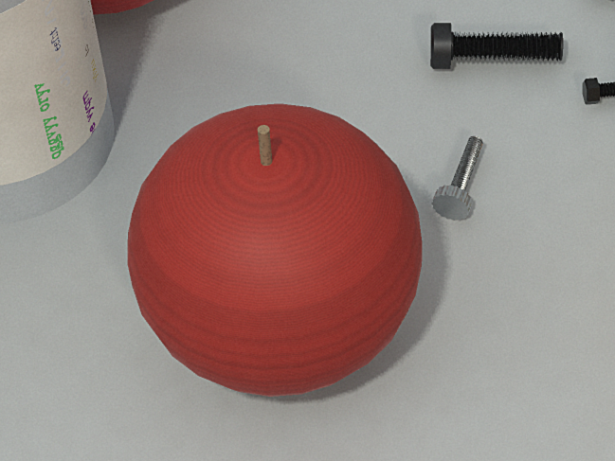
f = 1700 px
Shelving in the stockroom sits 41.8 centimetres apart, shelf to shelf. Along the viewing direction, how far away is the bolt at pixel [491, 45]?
45.2 centimetres
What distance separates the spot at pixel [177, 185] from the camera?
36.4 centimetres
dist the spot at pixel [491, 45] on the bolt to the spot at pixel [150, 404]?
13.6 centimetres
